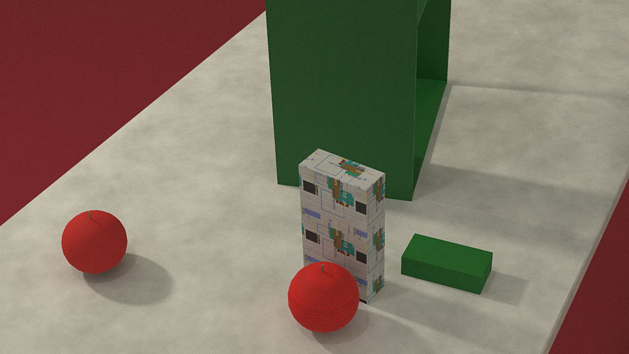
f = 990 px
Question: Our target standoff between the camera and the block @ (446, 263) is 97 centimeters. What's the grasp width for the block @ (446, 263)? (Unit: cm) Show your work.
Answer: Distance from the camera ≈ 115.4 cm
Edges: (440, 284), (451, 242)
Span in the image = sqrt((451 - 440)^2 + (284 - 242)^2) = 43 px
Actual span = distance from the camera * span in the image / focal length = 115.4 * 43 / 990 = 5.0 cm
